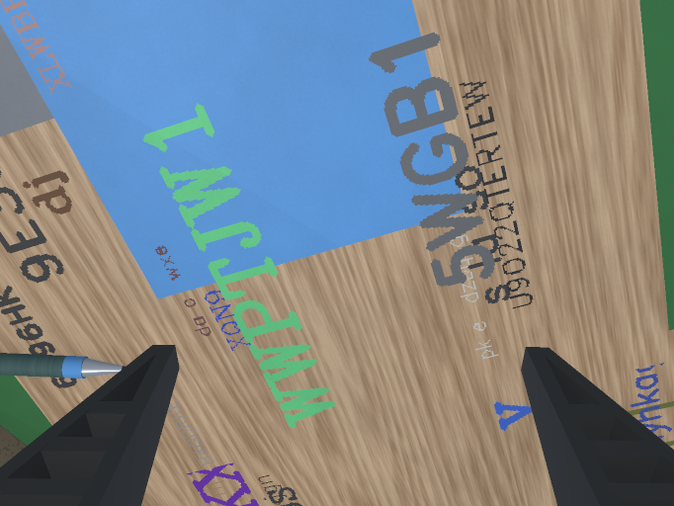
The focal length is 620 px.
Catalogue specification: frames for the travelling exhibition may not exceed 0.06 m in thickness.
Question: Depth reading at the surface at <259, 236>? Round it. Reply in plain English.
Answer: That's 0.24 m.

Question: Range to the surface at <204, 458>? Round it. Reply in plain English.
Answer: 0.3 m from the camera.

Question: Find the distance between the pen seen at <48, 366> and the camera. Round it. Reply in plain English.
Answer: 0.26 m.

